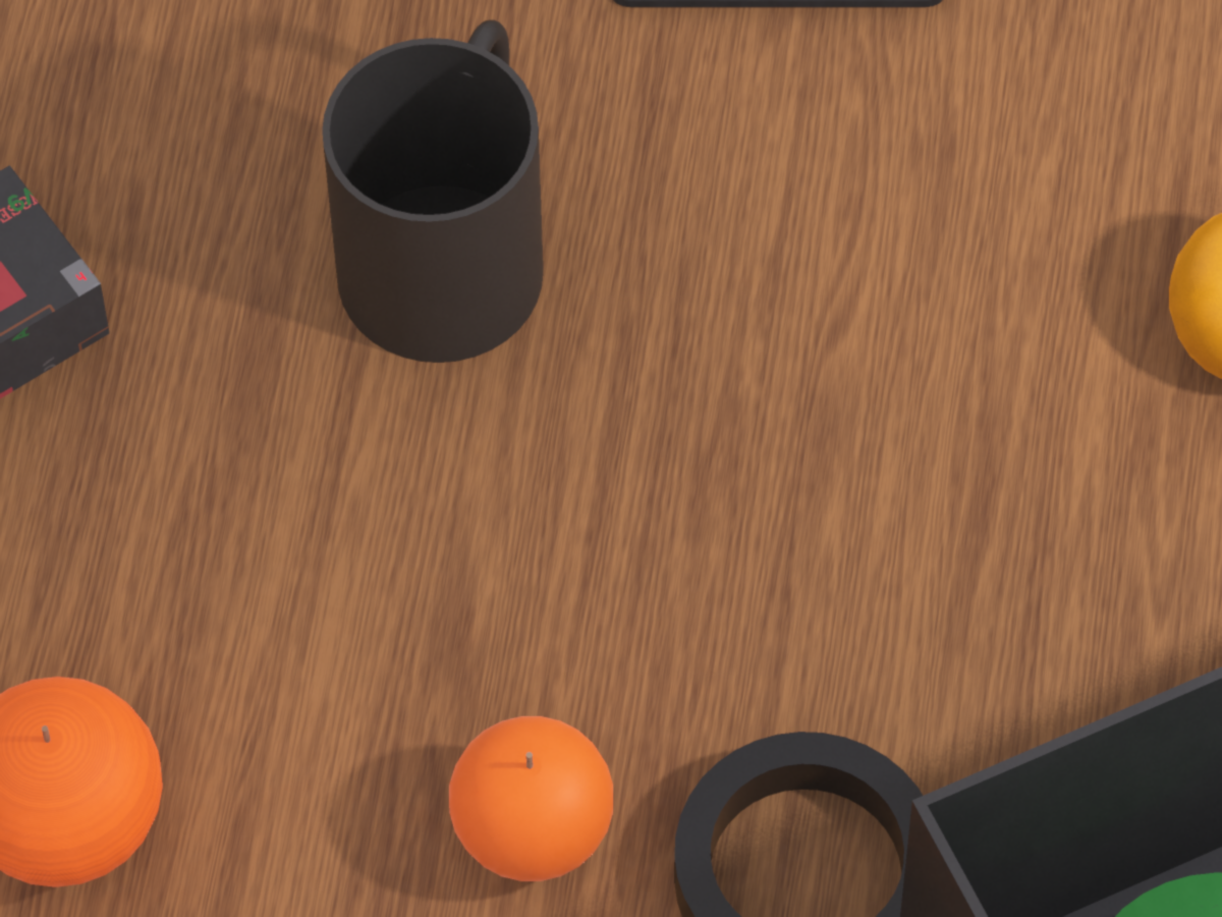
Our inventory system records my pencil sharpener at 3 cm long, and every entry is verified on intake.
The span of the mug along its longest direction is 14 cm.
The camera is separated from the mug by 222 cm.
